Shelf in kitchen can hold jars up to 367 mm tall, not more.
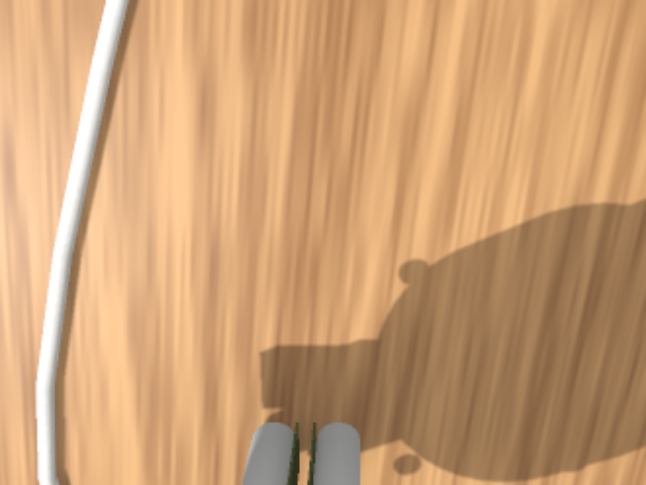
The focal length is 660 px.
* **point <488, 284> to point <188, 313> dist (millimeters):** 61
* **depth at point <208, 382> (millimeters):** 144
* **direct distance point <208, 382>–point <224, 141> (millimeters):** 52
